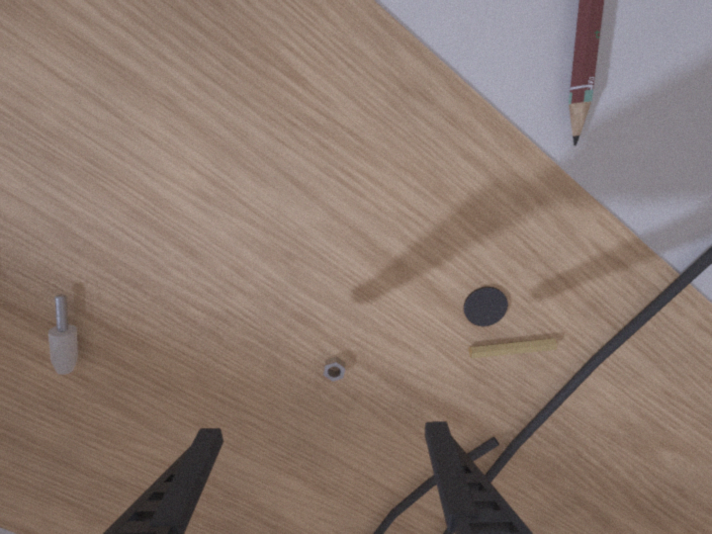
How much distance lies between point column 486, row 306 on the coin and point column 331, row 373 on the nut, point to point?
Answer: 3.1 inches
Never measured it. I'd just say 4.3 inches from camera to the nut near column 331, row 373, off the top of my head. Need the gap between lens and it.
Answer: 6.6 inches
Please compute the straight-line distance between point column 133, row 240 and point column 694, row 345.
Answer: 10.3 inches
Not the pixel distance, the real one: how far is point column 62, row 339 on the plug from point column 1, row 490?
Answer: 5.1 inches
